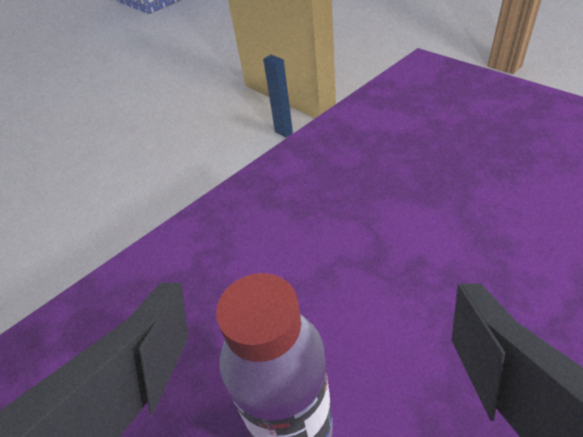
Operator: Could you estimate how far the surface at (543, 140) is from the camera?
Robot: approximately 39.4 cm
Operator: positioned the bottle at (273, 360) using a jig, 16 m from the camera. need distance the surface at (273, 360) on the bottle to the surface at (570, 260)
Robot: approximately 24.7 cm
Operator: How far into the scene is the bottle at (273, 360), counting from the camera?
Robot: About 16.2 cm, going by the photo. Is 16 m a typo?
